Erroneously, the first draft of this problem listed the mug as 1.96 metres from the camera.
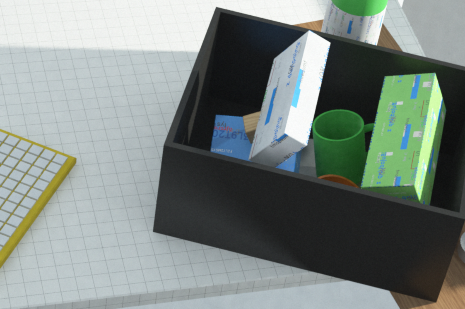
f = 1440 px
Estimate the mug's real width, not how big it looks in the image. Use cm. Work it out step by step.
Distance ≈ 201.0 cm
Edge pixels: (313, 140), (365, 149)
Size in the image = √((365 − 313)² + (149 − 140)²) = 53 px
Physical size = distance × size in the image / focal length = 201.0 × 53 / 1440 = 7.4 cm
